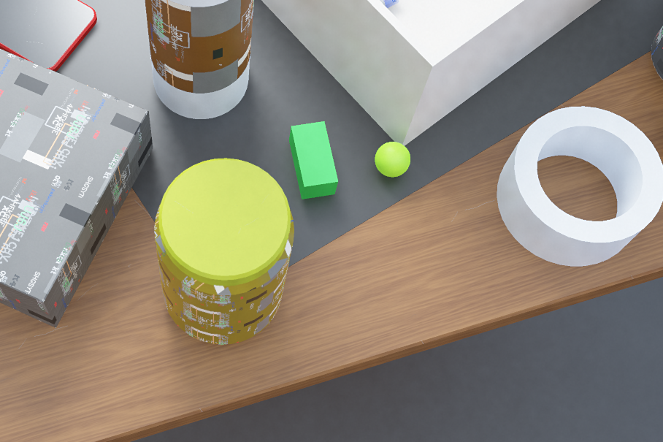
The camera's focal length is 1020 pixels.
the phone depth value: 32.2 inches
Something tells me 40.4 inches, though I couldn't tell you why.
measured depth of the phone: 32.2 inches
